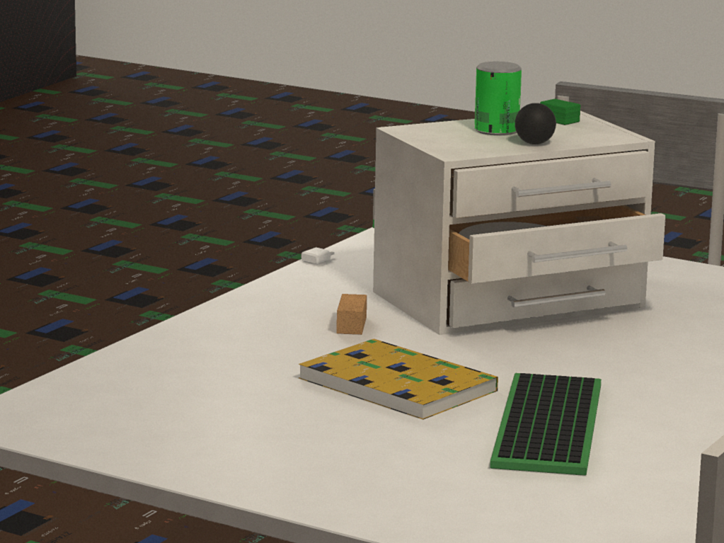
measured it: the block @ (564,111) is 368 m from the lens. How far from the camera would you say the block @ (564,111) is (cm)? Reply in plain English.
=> I think there's been a mix-up: it looks like 368 cm, not 368 m.
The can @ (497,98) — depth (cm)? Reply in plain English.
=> The can @ (497,98) sits about 358 cm away.
